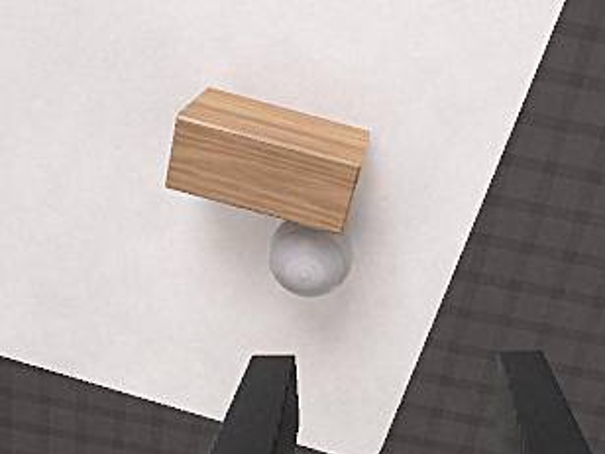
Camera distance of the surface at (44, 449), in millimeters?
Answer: ~446 mm
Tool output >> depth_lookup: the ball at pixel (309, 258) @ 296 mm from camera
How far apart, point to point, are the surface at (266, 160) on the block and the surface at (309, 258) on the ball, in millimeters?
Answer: ~48 mm
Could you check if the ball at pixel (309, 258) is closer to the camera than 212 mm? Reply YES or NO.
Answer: NO
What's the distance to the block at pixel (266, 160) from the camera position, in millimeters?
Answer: ~273 mm
